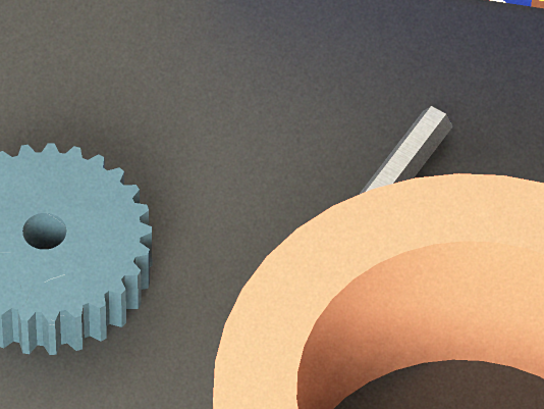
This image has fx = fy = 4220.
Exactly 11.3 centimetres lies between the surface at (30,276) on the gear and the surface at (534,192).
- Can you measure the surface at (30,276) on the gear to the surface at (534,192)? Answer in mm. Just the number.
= 113
